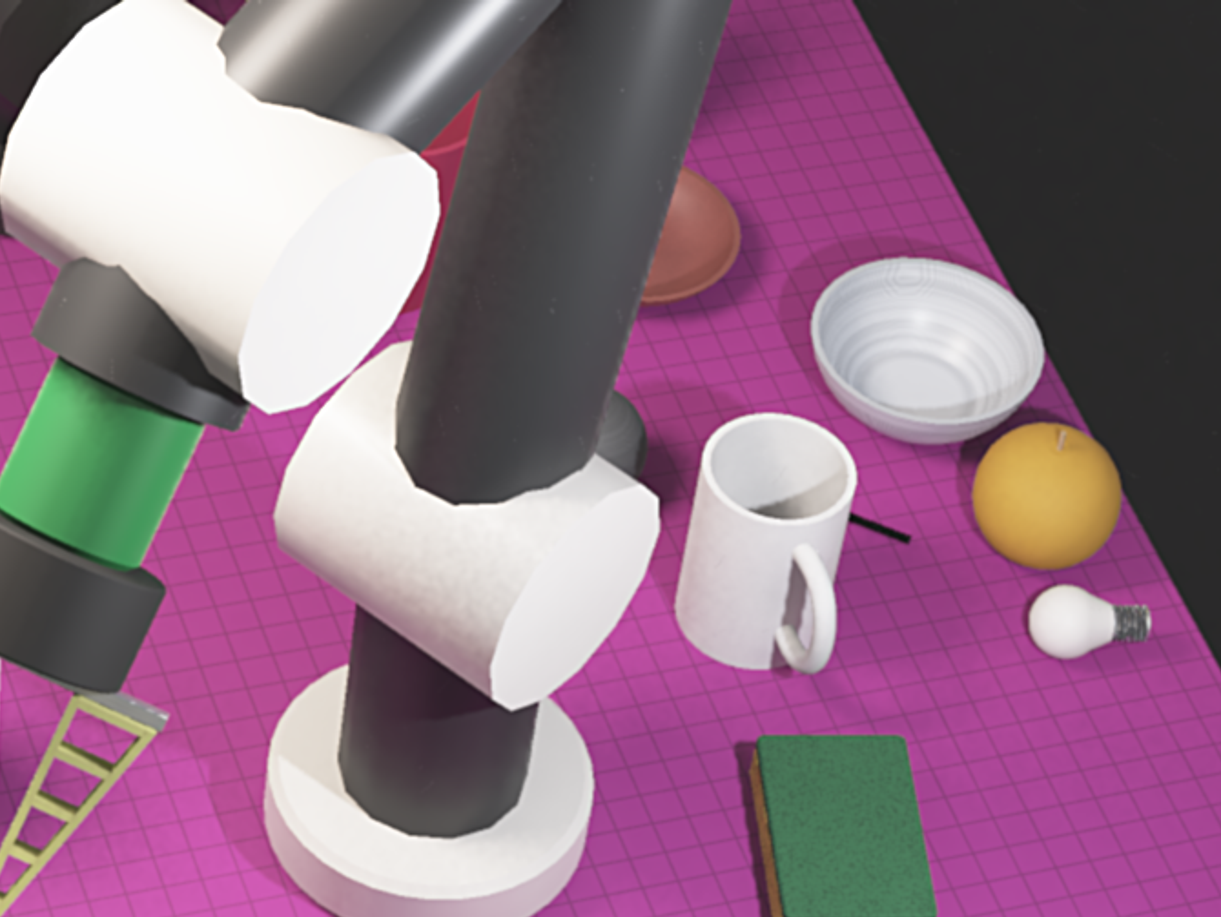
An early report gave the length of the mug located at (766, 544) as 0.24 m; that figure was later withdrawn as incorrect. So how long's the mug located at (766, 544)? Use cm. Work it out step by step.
Distance ≈ 221.5 cm
Edges: (748, 668), (782, 417)
Span in pixels = √((782 - 748)² + (668 - 417)²) = 253 px
Focal length ≈ 5050 px
Physical span = distance × span in pixels / focal length = 221.5 × 253 / 5050 = 11.1 cm
